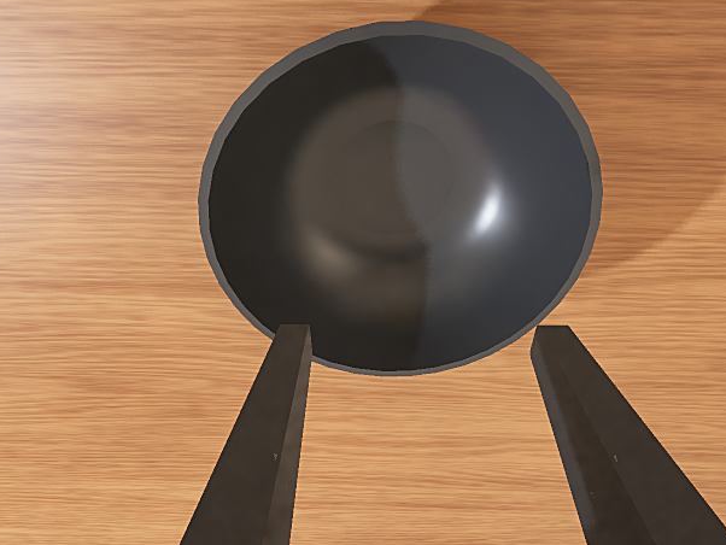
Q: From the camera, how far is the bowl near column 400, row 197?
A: 18.8 cm
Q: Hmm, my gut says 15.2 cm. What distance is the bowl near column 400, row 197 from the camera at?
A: 18.8 cm
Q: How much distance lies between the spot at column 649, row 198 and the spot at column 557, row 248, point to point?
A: 6 cm
